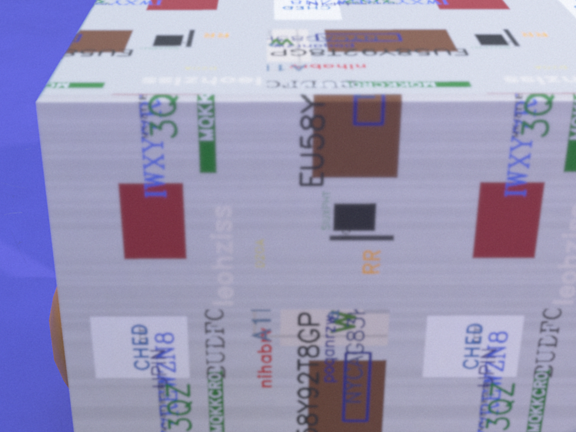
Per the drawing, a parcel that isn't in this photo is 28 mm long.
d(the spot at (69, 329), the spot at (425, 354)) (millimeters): 56
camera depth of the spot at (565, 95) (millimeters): 139
